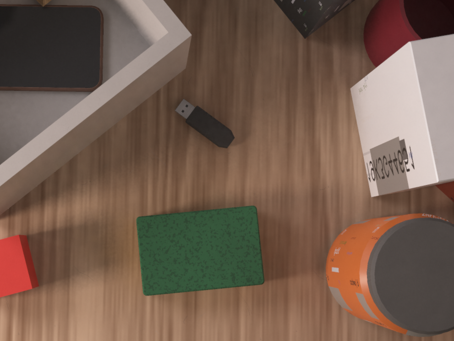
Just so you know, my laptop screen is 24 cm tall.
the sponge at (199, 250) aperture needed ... 6 cm
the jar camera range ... 59.4 cm
